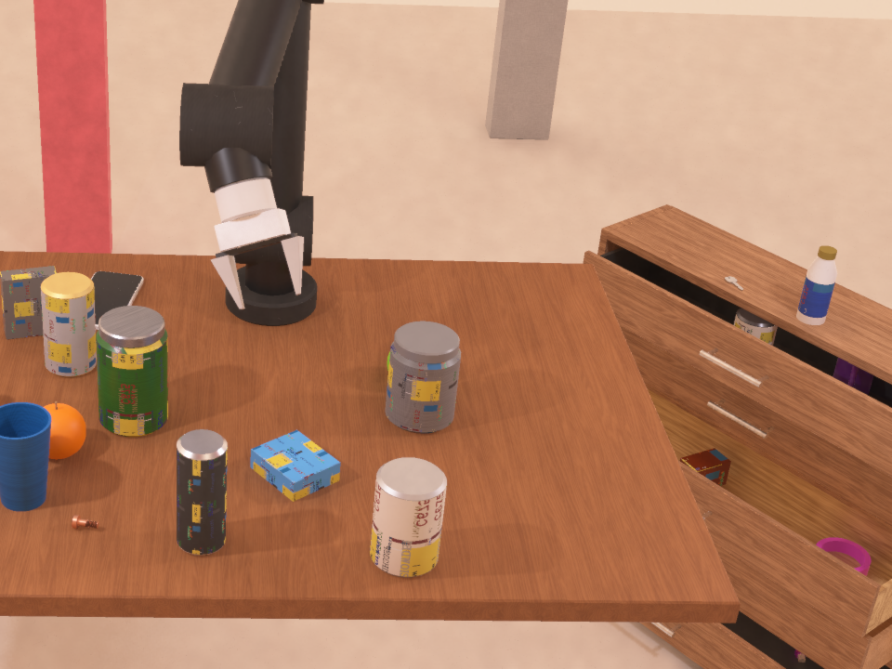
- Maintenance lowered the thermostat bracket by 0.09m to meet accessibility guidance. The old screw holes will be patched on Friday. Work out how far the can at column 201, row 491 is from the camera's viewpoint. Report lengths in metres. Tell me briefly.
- I'd estimate 1.53m.
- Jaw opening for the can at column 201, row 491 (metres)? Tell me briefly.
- Just about 0.05m.
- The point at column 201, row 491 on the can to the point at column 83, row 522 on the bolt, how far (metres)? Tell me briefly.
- They're about 0.16m apart.
